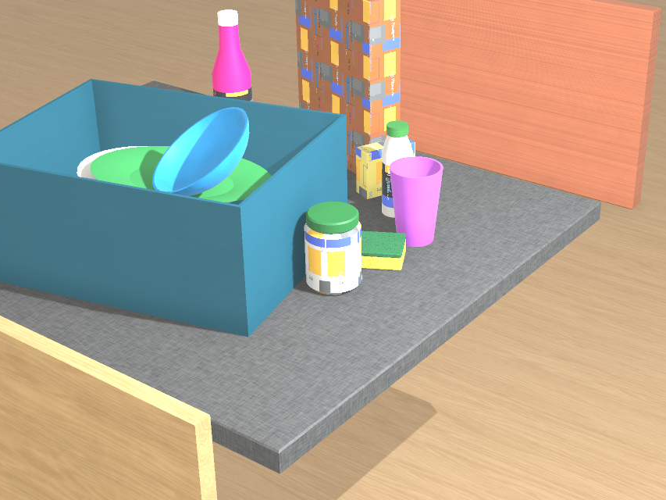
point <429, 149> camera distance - 3.7 m.
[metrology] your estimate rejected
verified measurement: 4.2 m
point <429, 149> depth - 4.2 m.
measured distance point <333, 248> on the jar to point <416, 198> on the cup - 0.2 m.
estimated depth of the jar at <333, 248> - 1.6 m.
